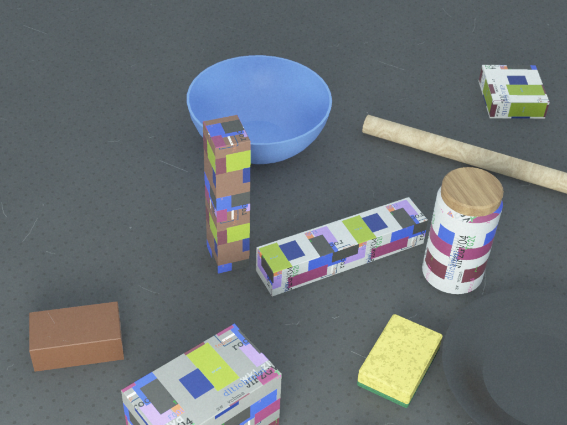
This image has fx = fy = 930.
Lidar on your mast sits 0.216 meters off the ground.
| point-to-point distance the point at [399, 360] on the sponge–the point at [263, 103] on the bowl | 0.456 meters |
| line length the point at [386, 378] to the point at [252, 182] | 0.344 meters |
